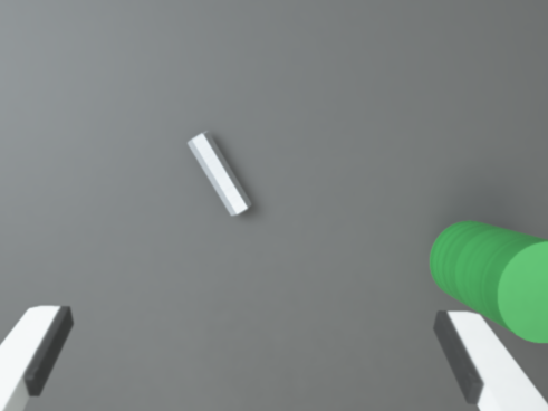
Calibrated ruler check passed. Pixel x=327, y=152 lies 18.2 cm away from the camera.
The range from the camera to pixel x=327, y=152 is 18.2 cm.
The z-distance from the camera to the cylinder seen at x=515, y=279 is 15 cm.
